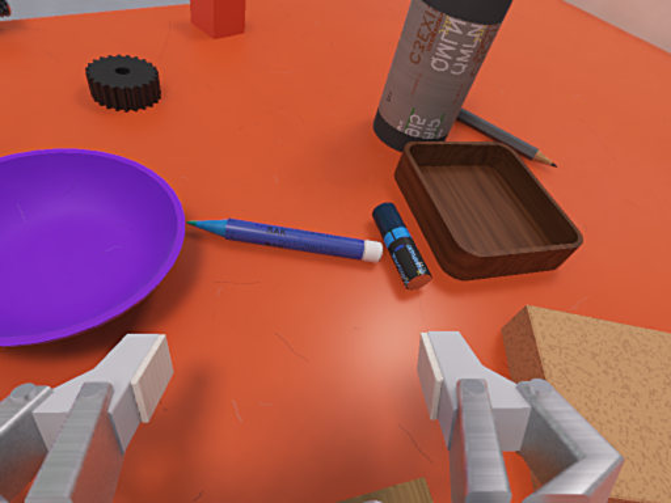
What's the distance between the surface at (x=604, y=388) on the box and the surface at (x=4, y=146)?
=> Around 30.8 cm.
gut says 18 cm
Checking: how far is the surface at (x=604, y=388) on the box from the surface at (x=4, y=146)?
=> Somewhere around 30.8 cm.
